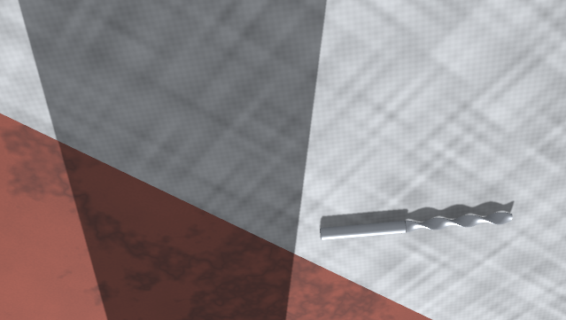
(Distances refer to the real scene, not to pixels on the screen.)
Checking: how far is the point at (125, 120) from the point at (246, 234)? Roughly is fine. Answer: about 7 cm
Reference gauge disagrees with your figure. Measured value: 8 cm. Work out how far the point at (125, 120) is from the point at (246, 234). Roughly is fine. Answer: 8 cm
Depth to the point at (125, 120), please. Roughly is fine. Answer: about 25 cm
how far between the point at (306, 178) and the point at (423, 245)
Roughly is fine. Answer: about 7 cm
